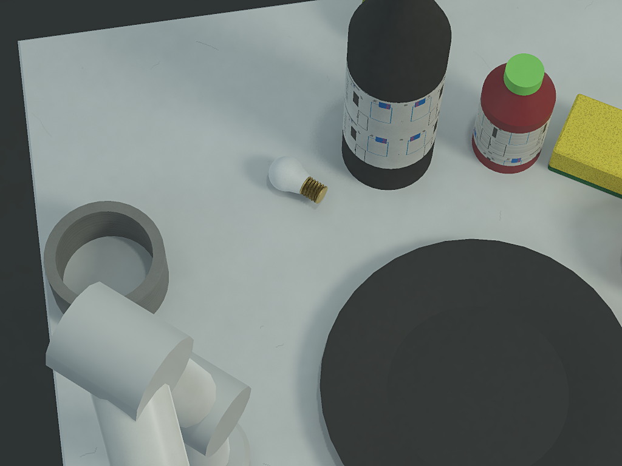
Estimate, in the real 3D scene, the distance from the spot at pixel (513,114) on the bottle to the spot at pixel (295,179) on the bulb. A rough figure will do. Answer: 0.2 m
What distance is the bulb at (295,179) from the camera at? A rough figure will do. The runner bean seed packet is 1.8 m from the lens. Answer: 1.3 m
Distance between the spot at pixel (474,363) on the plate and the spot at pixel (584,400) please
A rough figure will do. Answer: 0.1 m
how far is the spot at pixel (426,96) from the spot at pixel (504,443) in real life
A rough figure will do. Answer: 0.3 m
